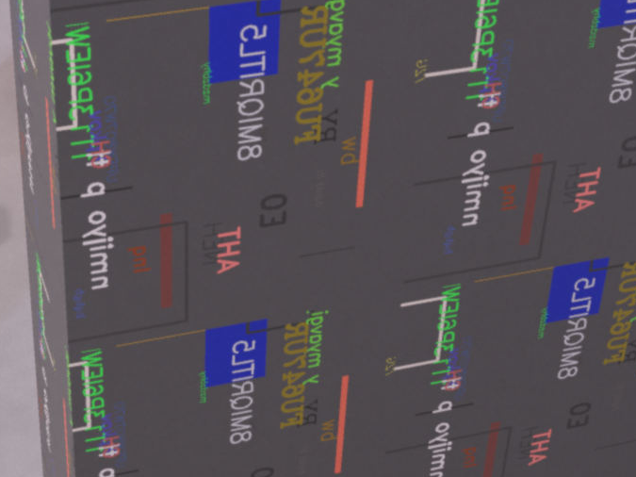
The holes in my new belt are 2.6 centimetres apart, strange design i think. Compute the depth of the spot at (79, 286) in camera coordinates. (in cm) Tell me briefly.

Roughly 44.5 cm from the viewpoint.

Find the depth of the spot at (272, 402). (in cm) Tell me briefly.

Roughly 49.2 cm from the viewpoint.

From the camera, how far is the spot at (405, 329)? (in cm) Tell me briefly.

Estimated at 49 cm.

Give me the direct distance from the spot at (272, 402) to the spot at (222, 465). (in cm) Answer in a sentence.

My estimate is 2.5 cm.

